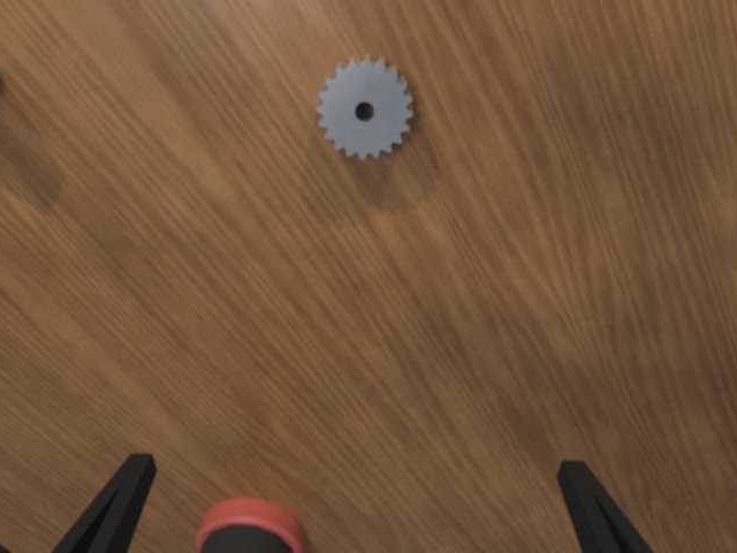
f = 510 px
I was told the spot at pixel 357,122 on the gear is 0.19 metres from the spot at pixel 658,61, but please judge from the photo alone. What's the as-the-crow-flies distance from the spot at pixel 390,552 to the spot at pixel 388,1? 0.428 metres
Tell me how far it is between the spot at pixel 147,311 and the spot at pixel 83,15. 0.172 metres
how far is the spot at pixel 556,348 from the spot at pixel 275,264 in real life 0.189 metres
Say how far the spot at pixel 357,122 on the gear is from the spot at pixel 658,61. 0.147 metres
